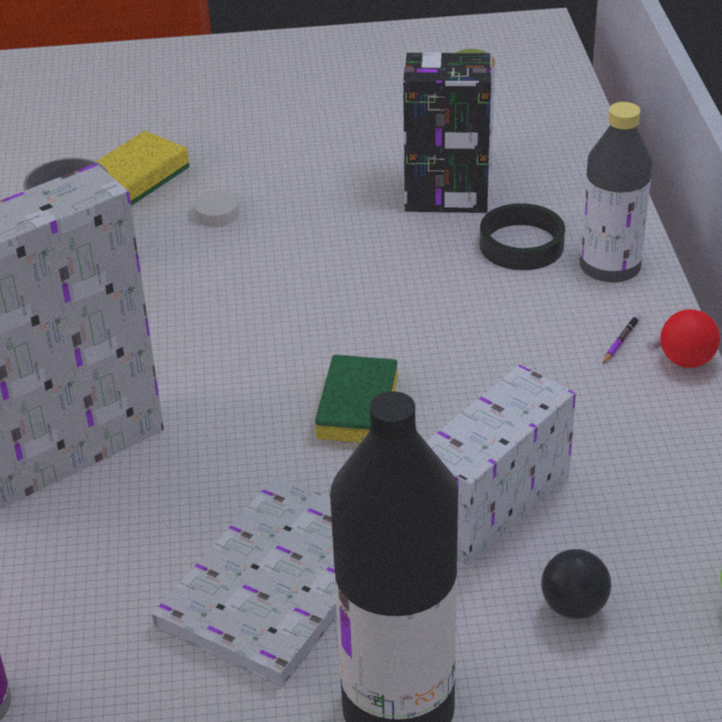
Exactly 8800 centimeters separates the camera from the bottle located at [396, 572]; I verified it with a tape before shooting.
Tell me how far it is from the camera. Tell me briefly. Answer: It looks closer to 105.2 centimeters, so I'd double-check that 8800 centimeters.
